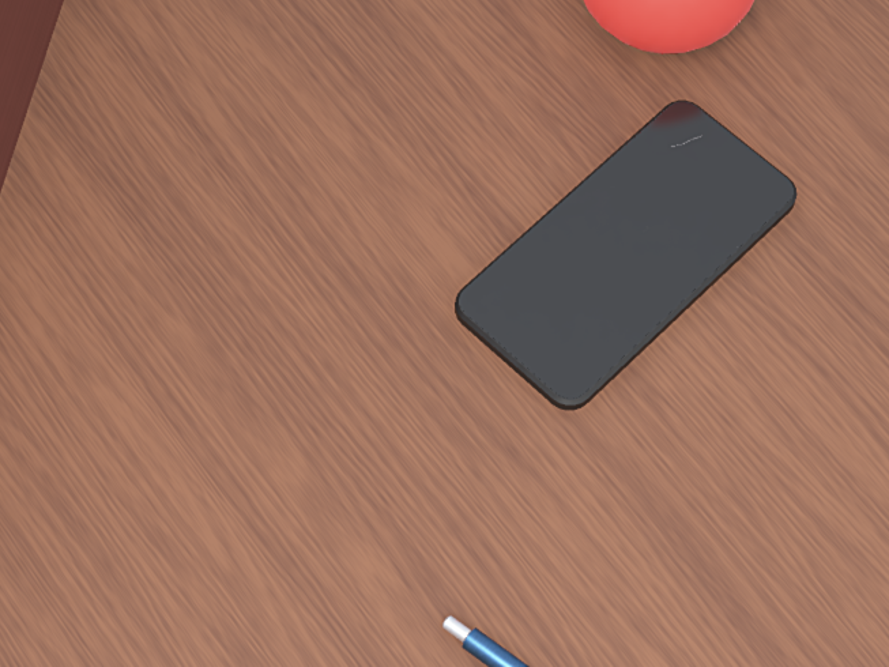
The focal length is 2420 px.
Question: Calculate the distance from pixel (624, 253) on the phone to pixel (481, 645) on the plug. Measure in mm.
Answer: 176 mm

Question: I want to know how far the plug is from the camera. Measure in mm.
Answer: 894 mm

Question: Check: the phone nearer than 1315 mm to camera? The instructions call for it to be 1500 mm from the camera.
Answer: Yep

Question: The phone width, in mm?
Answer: 69 mm

